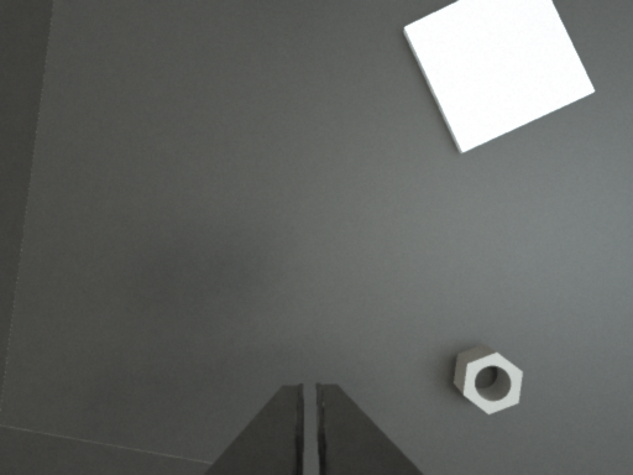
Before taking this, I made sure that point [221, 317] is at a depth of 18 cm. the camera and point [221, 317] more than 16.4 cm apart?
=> yes
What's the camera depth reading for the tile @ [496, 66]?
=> 16.9 cm
